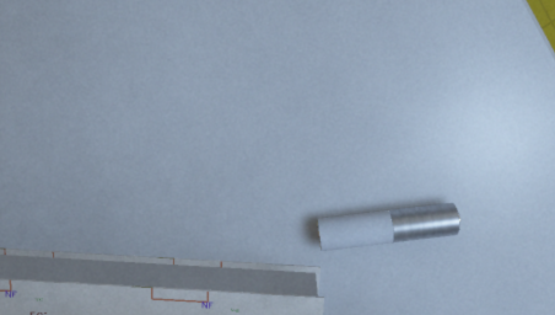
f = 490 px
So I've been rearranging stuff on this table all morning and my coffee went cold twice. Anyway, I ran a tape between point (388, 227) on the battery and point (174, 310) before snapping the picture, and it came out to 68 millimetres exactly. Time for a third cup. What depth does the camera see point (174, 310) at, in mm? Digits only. 137
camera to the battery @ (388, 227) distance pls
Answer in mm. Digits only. 147
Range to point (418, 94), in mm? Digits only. 151
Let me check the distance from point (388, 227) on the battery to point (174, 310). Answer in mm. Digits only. 68
